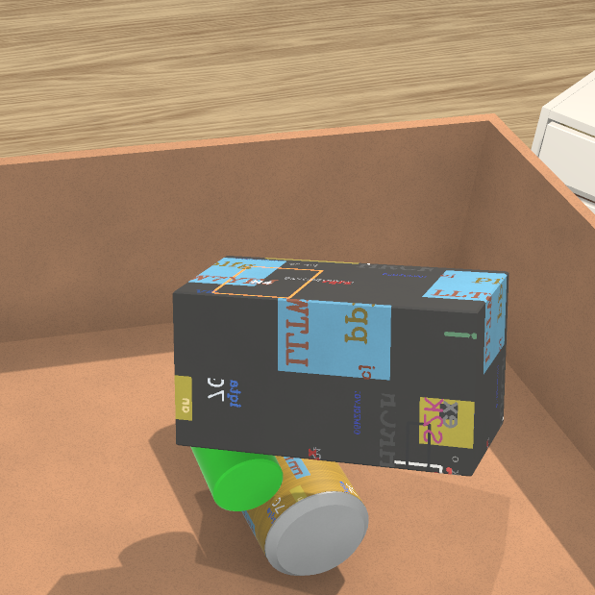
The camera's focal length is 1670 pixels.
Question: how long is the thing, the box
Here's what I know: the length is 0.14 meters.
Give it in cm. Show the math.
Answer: Real size = 14.0 cm (from the question)
So the length is 14.0 cm.
